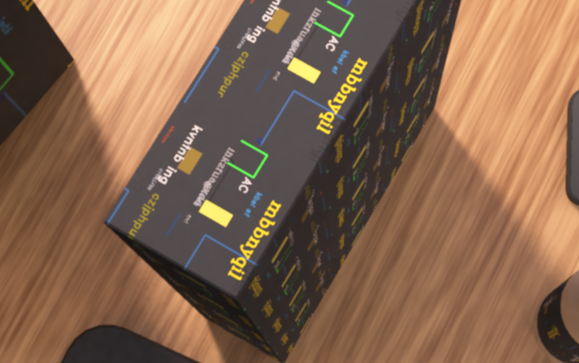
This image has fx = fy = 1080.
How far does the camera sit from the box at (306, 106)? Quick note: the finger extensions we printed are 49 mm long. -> 388 mm
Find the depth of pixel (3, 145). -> 682 mm
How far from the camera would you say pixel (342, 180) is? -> 459 mm
